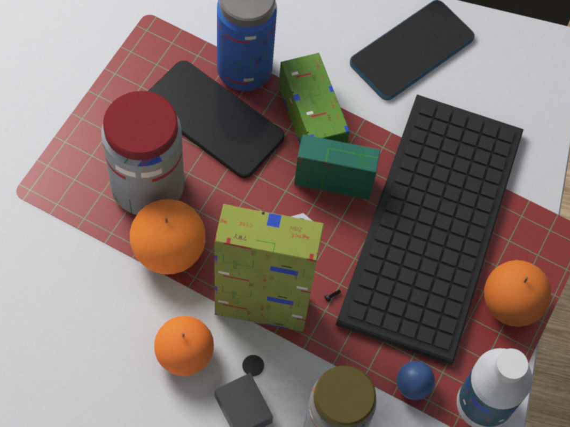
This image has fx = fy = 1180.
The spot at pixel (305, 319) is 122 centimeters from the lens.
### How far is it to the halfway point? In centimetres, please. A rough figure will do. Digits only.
61

